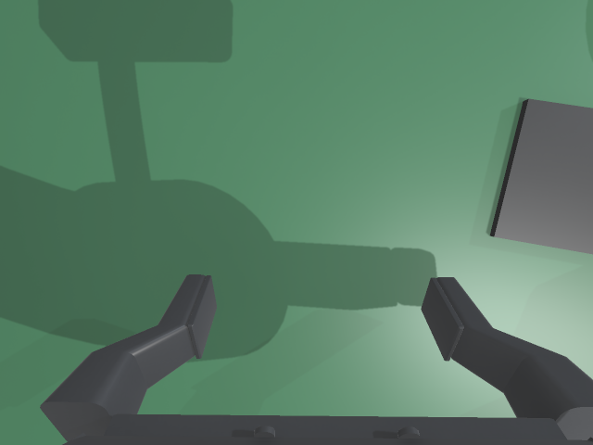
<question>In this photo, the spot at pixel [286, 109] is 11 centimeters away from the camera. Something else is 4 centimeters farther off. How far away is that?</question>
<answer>15 centimeters</answer>
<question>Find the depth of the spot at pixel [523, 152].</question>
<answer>10.2 centimeters</answer>
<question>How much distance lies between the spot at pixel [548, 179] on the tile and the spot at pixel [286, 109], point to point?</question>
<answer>9.4 centimeters</answer>
